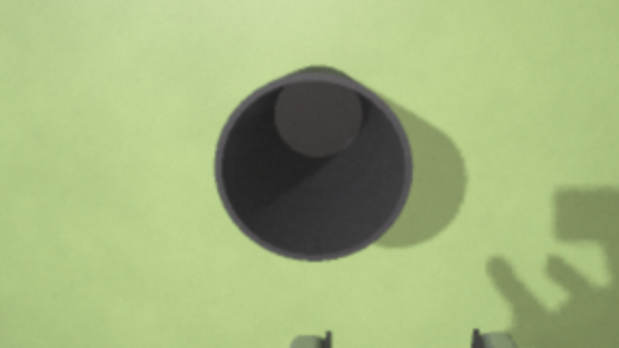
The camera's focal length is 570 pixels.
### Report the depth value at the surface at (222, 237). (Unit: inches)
13.7 in.

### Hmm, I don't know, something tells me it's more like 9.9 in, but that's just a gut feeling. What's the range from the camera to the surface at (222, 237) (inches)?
13.7 in.

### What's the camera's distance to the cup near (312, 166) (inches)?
12.4 in.

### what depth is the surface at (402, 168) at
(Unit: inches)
8.9 in.

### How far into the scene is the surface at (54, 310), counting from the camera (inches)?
14.7 in.

